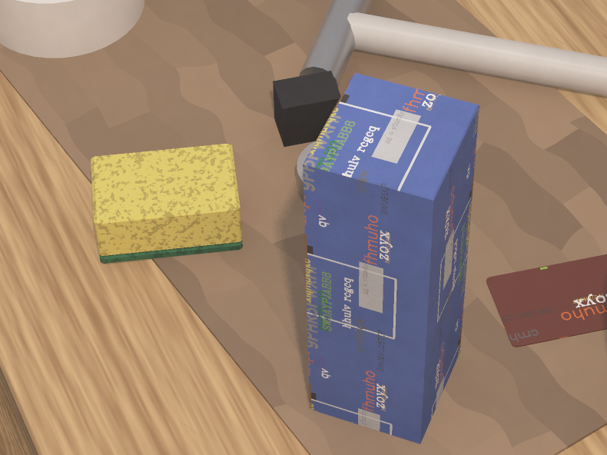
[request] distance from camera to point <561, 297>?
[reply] 100.8 cm
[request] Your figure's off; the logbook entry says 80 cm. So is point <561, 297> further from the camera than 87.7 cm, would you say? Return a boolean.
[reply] false
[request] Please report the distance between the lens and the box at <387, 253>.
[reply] 66.3 cm
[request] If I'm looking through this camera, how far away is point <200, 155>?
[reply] 82.5 cm
